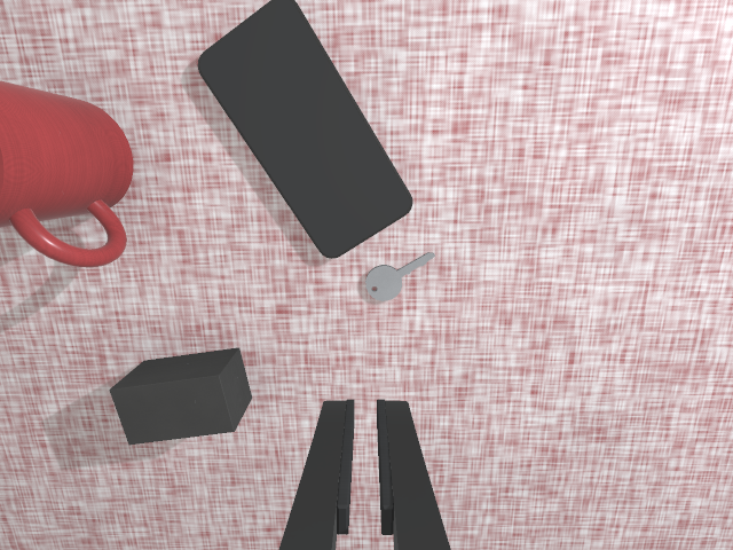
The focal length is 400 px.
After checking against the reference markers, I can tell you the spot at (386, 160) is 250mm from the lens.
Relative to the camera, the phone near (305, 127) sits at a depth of 246mm.
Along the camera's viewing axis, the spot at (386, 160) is 250mm out.
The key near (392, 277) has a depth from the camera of 275mm.
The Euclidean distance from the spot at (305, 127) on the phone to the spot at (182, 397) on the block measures 190mm.
